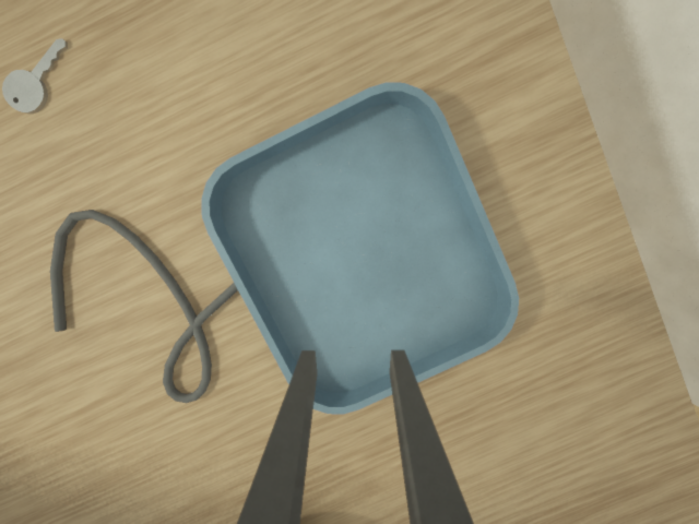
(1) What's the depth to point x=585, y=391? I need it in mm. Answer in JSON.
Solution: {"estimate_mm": 240}
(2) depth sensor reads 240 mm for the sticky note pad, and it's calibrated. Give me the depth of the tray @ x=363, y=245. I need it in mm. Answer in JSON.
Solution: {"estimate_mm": 222}
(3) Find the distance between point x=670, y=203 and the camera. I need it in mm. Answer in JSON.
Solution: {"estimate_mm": 352}
